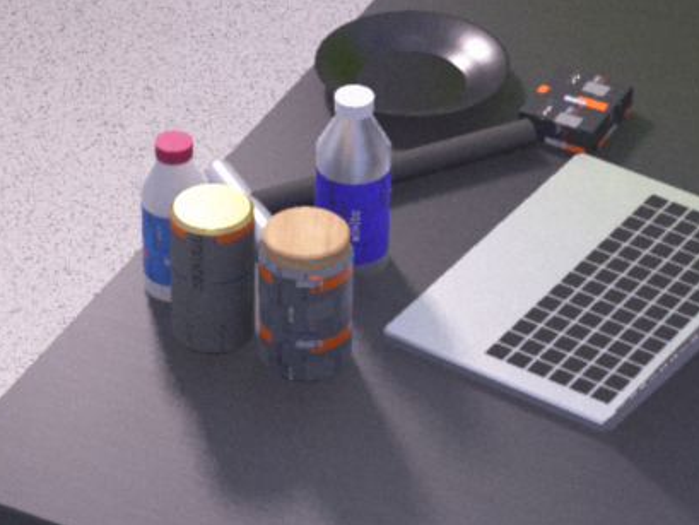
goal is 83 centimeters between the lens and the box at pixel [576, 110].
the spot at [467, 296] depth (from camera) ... 263 centimeters.
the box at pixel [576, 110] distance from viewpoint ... 282 centimeters.
